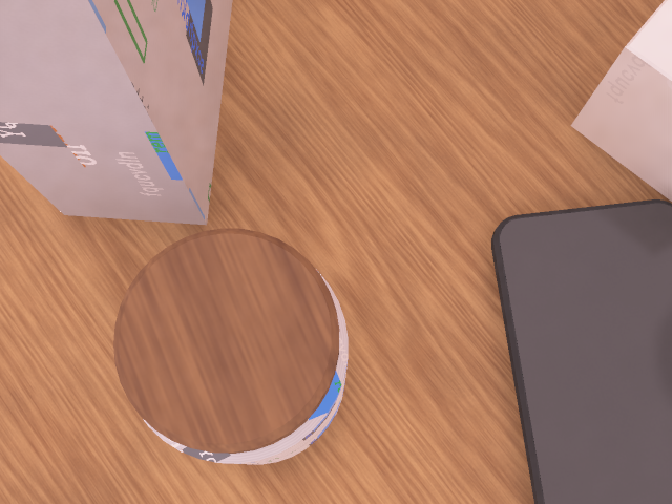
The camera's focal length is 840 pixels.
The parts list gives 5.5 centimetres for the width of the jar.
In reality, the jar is 5.5 centimetres wide.
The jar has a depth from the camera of 18.8 centimetres.
